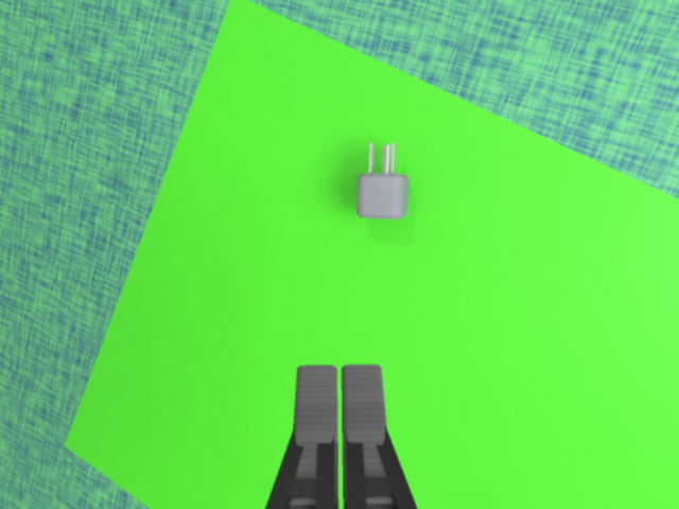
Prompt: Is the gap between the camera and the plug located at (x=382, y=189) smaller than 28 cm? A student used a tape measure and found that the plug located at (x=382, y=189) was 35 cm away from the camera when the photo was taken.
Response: no

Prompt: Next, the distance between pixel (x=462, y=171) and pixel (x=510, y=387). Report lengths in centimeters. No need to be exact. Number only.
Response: 18

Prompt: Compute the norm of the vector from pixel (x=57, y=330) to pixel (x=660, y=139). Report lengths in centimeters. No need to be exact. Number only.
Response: 58

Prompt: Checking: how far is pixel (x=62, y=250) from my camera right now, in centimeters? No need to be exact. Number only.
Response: 50

